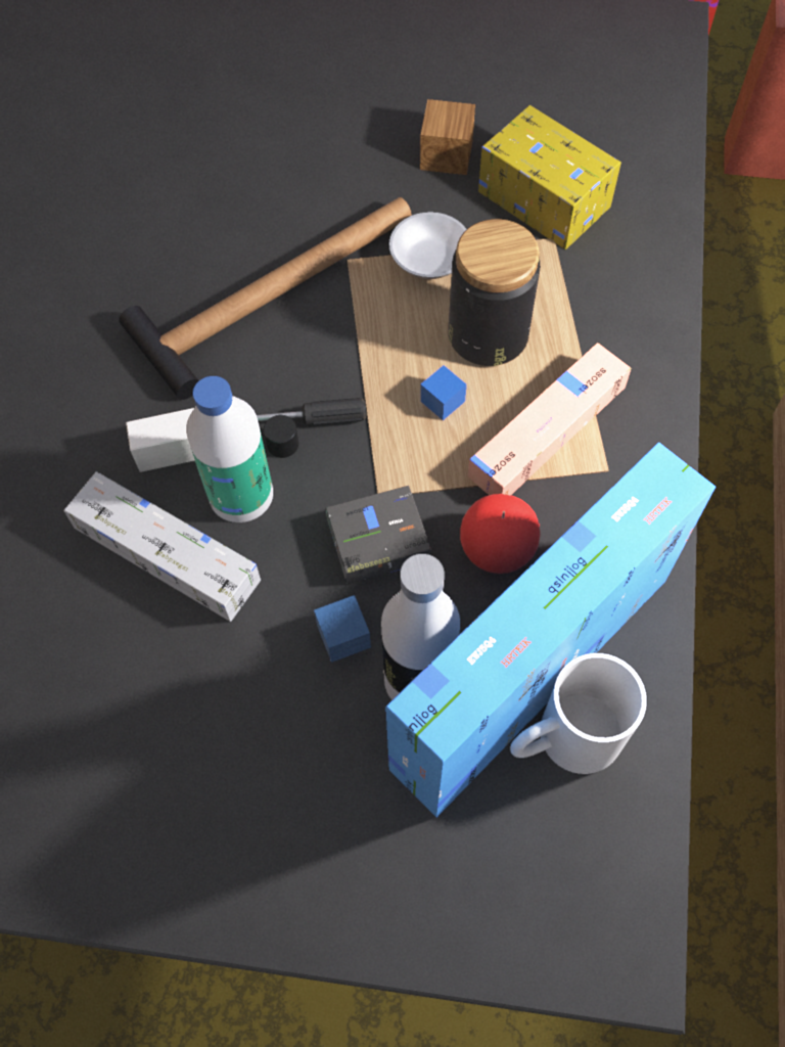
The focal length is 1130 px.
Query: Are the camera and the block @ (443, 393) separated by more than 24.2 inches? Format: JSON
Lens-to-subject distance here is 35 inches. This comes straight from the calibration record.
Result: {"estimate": true}
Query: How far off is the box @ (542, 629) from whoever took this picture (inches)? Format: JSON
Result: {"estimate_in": 26.3}
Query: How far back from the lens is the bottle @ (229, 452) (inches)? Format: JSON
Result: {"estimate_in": 30.7}
